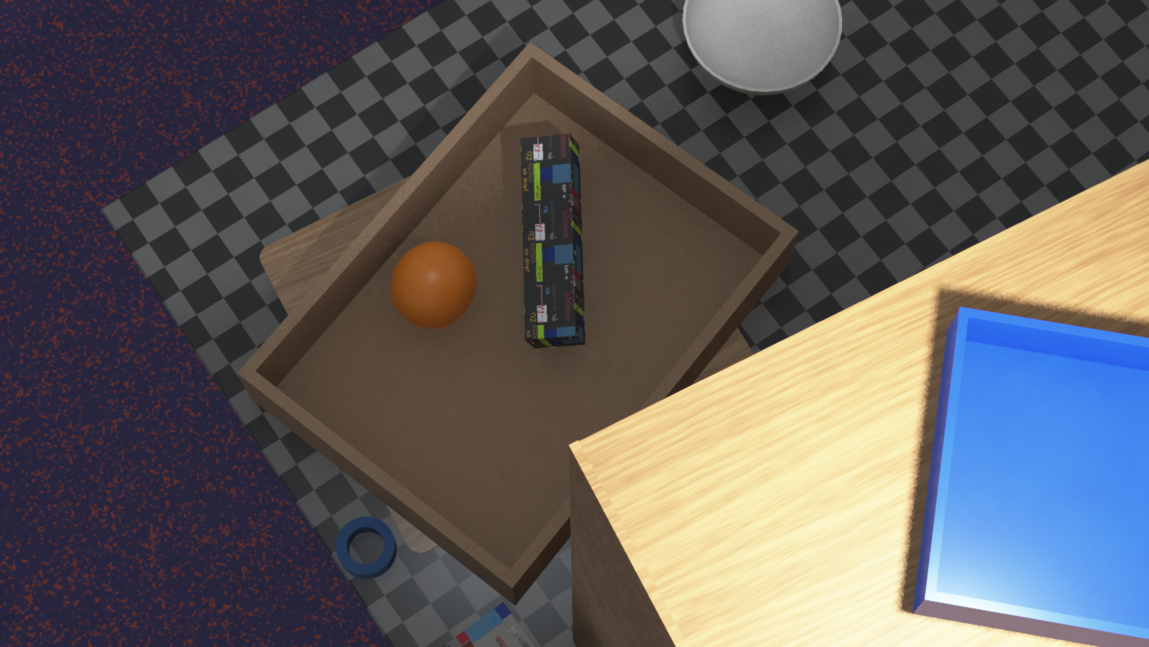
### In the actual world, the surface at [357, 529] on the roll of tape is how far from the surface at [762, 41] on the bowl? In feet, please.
about 2 ft

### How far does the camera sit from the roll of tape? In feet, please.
about 5.4 ft

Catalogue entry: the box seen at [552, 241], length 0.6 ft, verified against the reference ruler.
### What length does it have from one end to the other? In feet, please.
0.6 ft

